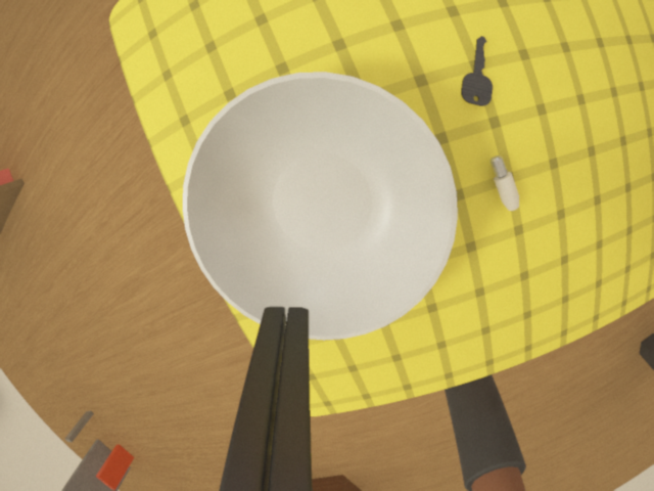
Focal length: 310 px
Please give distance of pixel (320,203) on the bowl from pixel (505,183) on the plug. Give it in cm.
Approximately 12.5 centimeters.
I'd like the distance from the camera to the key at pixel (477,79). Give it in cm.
Looks like 16.7 centimeters.
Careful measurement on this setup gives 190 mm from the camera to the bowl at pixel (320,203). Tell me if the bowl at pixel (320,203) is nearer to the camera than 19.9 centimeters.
yes
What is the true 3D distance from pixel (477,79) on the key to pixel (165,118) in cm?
Straight line: 20.1 centimeters.
